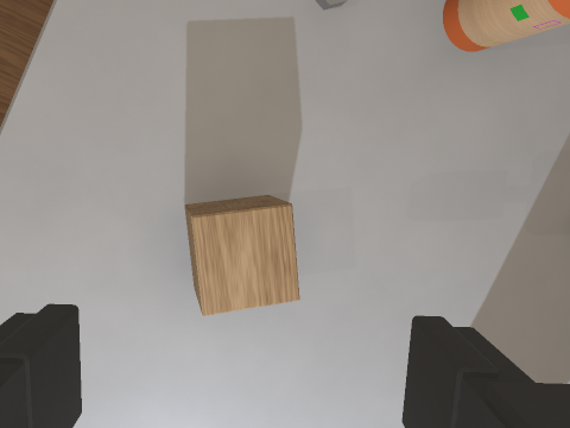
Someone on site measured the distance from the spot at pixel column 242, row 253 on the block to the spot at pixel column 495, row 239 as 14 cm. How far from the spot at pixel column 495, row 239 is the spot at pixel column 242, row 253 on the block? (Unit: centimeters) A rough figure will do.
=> 14
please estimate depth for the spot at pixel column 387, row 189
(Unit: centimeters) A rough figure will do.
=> 22
